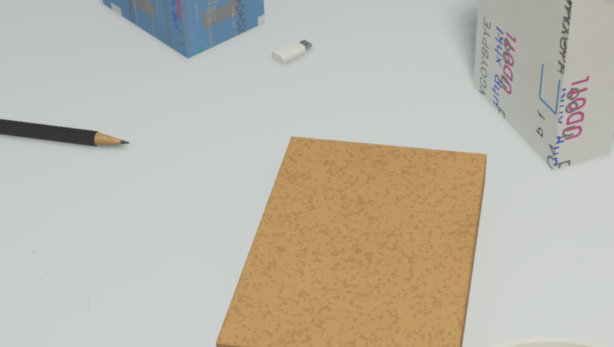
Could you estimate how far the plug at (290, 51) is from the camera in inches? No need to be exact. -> 28
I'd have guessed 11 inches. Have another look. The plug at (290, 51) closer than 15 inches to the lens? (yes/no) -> No
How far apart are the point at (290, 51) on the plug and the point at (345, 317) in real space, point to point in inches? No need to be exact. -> 10
